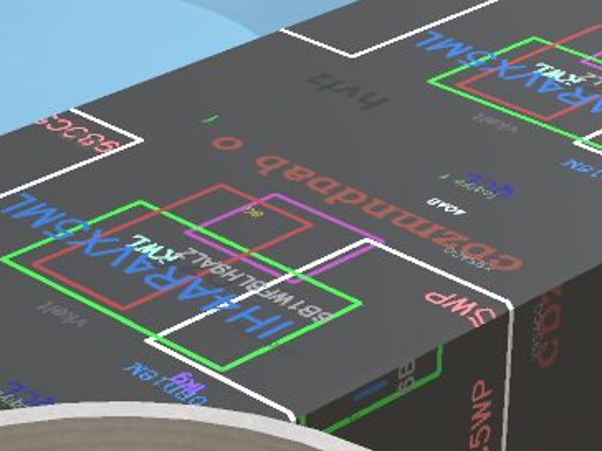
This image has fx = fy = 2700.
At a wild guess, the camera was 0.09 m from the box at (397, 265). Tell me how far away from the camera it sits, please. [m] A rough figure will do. 0.36 m
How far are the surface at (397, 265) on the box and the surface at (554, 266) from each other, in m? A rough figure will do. 0.02 m
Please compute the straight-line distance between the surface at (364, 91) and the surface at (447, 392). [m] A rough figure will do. 0.08 m
